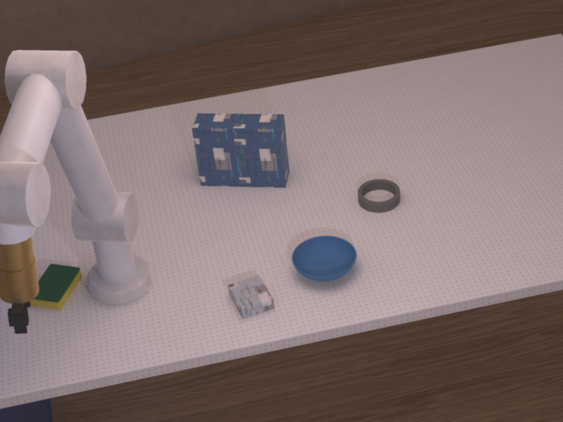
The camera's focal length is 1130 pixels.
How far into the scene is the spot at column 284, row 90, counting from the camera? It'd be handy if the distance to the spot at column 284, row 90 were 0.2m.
Approximately 3m.
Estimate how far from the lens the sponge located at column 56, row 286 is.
2.4m from the camera.
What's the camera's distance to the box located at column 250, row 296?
That's 2.3m.
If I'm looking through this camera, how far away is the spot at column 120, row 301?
The spot at column 120, row 301 sits about 2.3m away.
